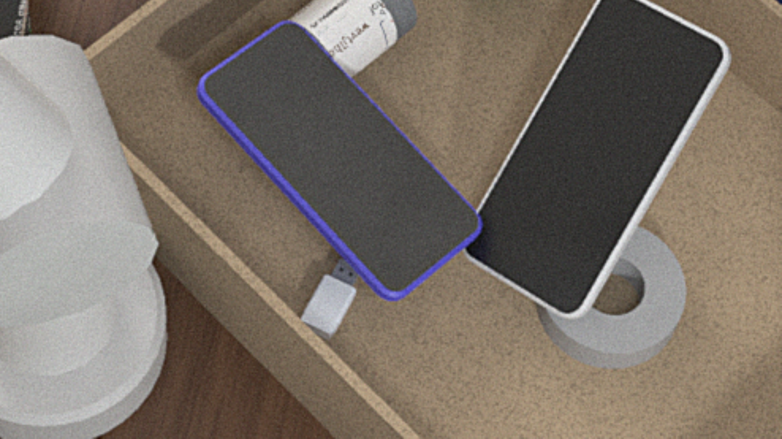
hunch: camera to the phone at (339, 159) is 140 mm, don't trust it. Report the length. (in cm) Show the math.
Distance from the camera ≈ 111.6 cm
Opposite edges: (240, 50), (440, 267)
Apparent span = √((440 − 240)² + (267 − 50)²) = 295 px
Focal length ≈ 2280 px
Actual span = distance from the camera × apparent span ÷ focal length = 111.6 × 295 ÷ 2280 = 14.4 cm
